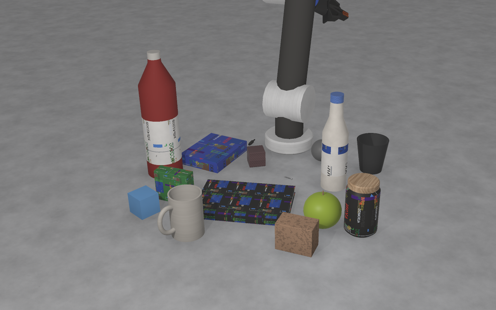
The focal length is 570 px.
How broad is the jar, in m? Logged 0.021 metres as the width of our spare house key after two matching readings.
0.068 metres
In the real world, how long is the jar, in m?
0.131 metres
